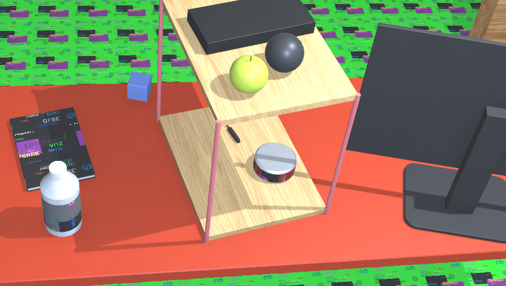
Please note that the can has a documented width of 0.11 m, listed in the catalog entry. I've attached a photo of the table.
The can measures 0.11 m across.
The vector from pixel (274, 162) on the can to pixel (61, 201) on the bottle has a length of 0.58 m.
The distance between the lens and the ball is 1.83 m.
